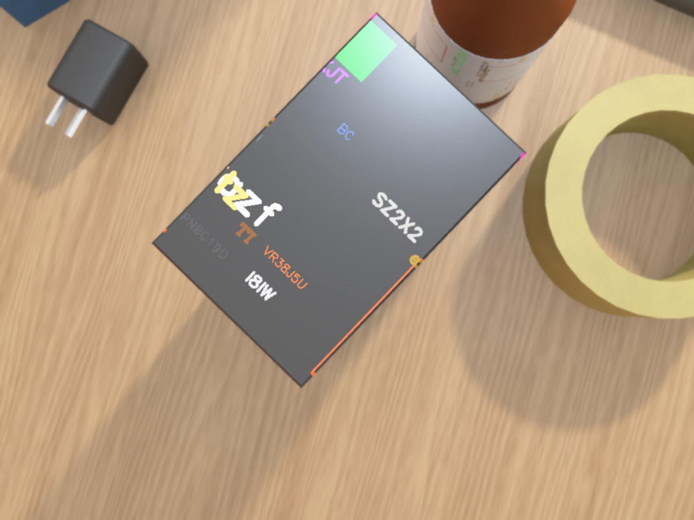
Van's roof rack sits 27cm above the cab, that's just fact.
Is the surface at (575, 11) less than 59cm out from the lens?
Yes.
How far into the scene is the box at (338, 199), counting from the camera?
24cm.
